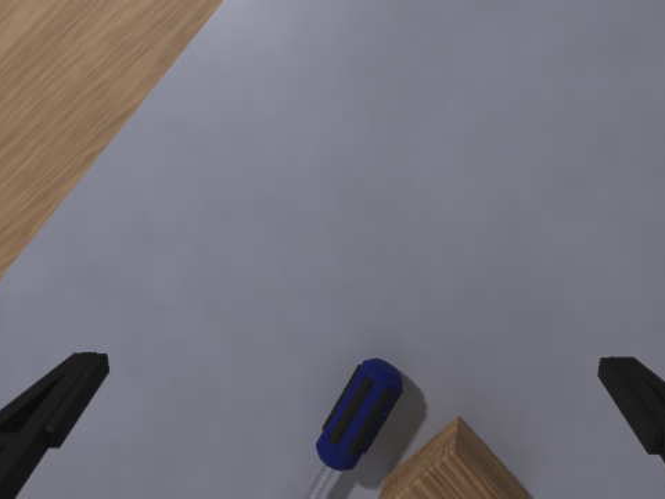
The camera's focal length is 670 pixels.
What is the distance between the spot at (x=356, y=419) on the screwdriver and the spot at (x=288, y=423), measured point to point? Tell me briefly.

roughly 0.037 m

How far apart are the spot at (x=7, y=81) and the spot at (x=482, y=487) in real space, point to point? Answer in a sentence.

They're about 0.254 m apart.

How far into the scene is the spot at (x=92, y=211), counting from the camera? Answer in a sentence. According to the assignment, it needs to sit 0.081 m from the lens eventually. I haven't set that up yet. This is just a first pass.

I'd estimate 0.287 m.

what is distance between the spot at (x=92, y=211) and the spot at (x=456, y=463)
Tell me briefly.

Roughly 0.18 m in a straight line.

